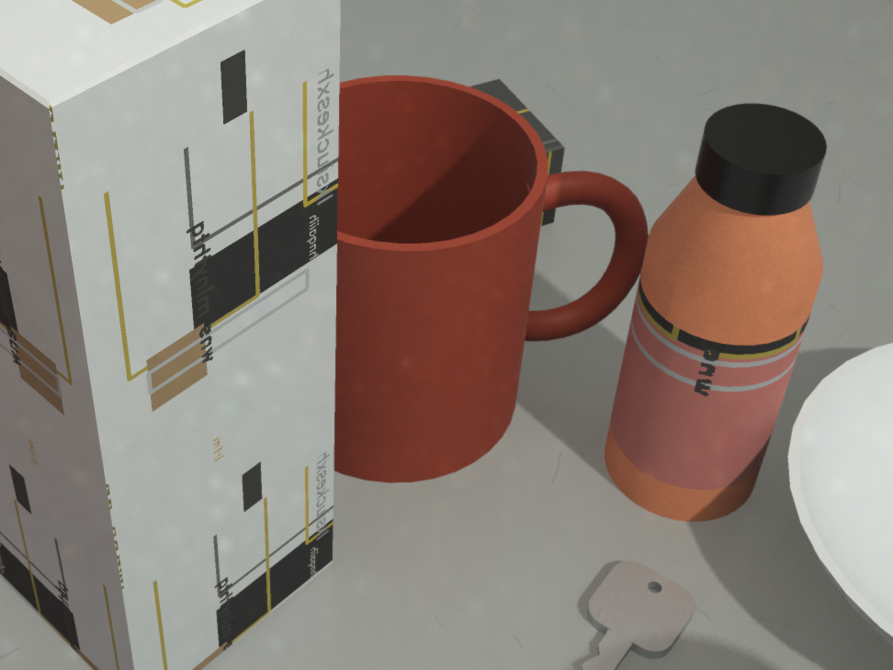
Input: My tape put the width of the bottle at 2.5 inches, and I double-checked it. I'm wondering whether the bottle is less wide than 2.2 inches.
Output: No.
